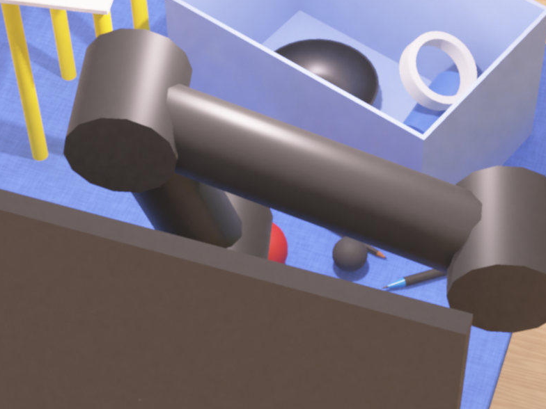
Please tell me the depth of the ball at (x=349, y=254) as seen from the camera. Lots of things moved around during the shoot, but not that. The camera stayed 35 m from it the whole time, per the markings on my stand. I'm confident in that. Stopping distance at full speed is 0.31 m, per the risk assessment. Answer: It looks closer to 1.89 m, so I'd double-check that 35 m.
